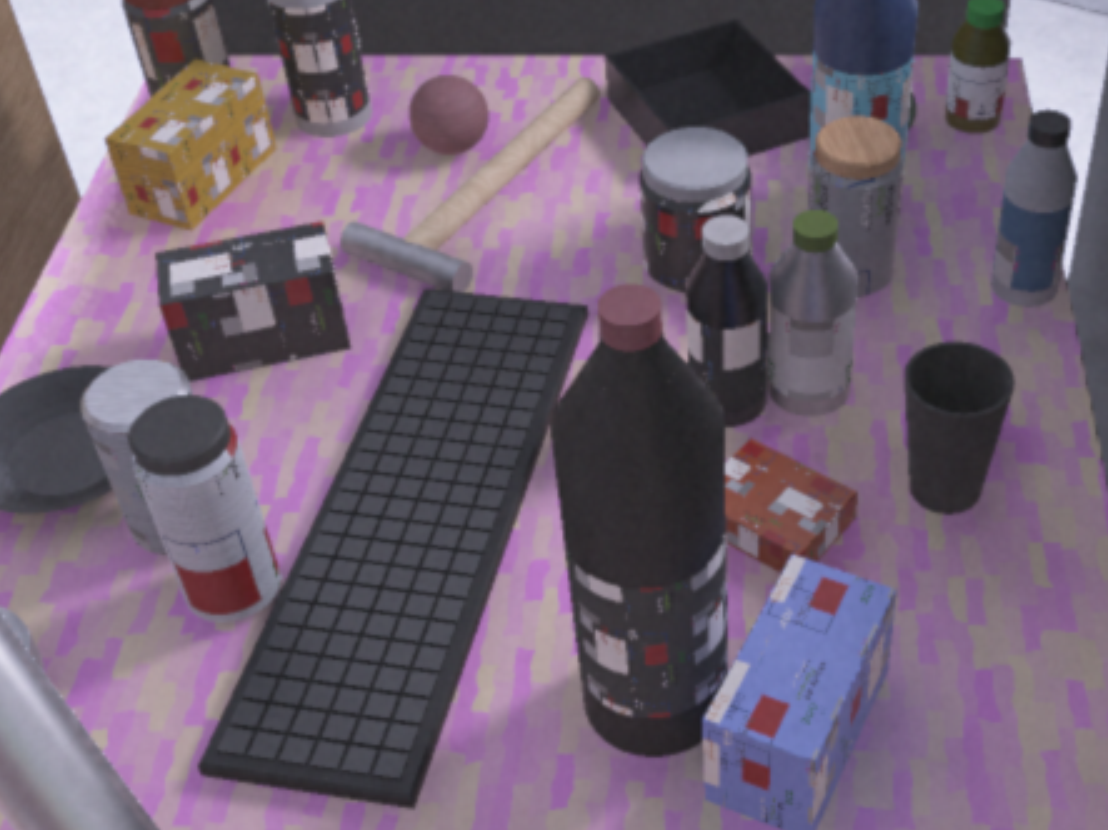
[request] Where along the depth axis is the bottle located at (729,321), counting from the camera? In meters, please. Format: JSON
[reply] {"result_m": 1.049}
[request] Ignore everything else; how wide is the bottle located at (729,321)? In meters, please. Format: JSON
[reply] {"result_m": 0.052}
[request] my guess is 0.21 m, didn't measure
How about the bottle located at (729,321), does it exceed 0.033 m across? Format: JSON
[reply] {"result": true}
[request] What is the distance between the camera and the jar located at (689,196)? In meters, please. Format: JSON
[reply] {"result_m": 1.156}
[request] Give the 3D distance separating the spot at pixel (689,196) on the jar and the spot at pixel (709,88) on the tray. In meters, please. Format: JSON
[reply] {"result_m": 0.299}
